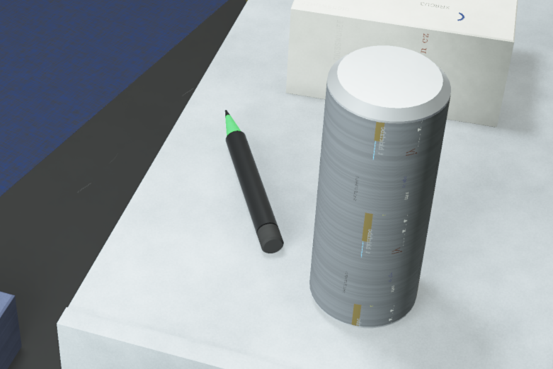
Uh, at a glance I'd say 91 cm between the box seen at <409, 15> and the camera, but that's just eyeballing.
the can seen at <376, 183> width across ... 5 cm
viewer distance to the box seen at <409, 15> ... 66 cm
